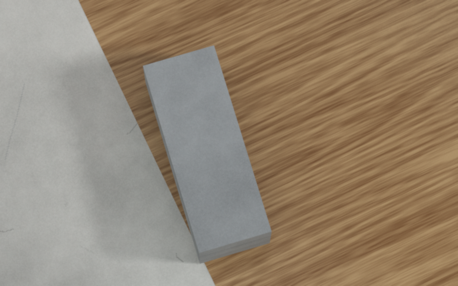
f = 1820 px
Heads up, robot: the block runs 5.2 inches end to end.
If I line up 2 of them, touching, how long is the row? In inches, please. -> 10.4 inches.
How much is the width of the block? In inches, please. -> 1.9 inches.
